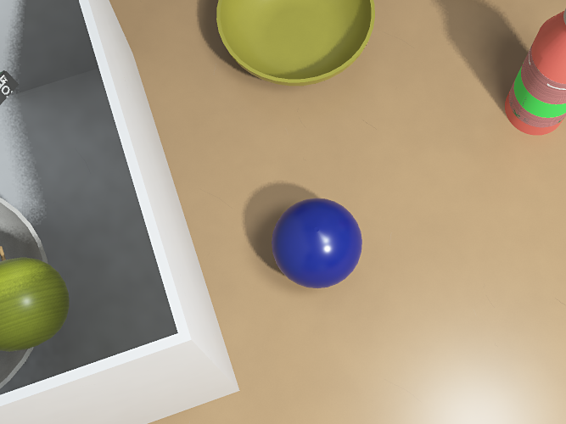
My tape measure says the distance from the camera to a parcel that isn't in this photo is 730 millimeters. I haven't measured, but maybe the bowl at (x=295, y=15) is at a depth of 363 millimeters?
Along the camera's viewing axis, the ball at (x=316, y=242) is 533 millimeters out.
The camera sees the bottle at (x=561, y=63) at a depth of 524 millimeters.
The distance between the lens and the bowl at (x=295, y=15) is 665 millimeters.
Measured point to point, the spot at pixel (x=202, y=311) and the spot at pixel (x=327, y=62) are 268 millimeters apart.
